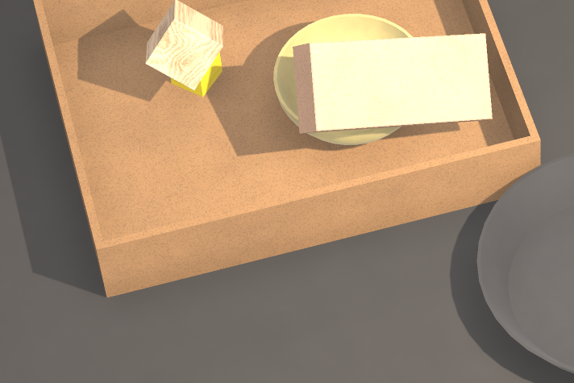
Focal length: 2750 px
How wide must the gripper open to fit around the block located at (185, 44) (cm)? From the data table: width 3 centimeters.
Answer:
3 centimeters
